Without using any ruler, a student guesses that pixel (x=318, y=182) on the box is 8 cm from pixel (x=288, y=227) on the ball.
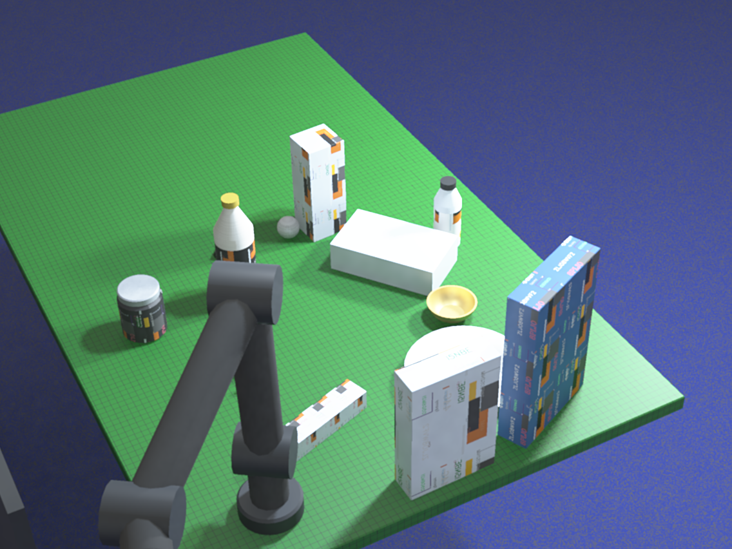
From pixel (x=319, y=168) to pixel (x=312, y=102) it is 53 cm.
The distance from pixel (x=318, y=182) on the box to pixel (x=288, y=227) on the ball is 12 cm.
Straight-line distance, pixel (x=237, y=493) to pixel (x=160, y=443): 43 cm.
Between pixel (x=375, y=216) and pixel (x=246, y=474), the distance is 72 cm.
